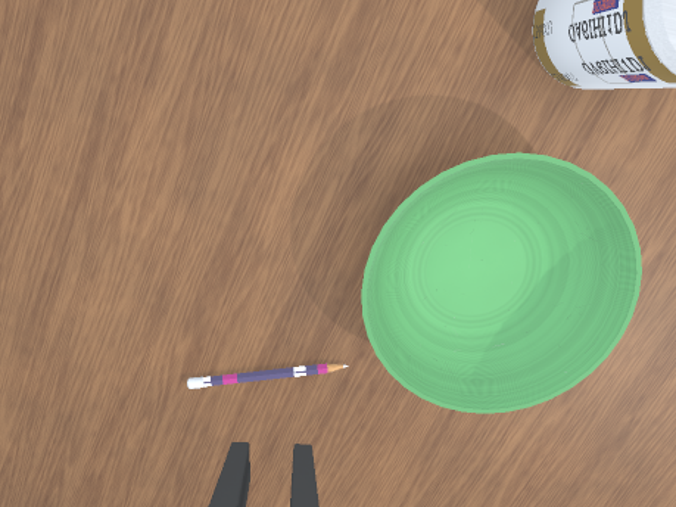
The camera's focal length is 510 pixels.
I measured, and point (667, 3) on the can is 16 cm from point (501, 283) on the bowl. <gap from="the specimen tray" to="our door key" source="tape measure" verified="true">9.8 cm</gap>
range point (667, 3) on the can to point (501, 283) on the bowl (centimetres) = 16
